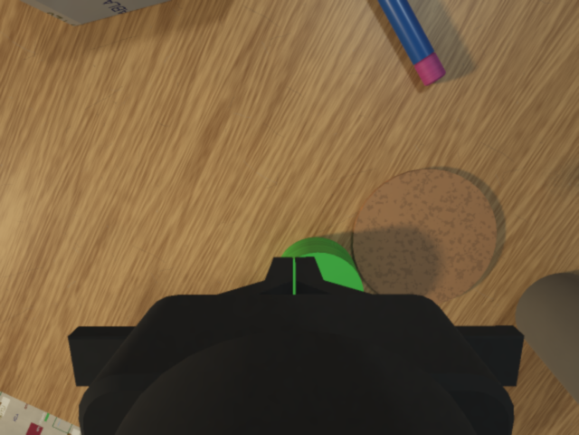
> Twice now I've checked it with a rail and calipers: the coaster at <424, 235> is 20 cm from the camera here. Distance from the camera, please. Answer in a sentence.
Relative to the camera, the coaster at <424, 235> sits at a depth of 20 cm.
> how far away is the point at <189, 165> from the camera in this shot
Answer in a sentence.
The z-distance from the camera to the point at <189, 165> is 19.9 cm.
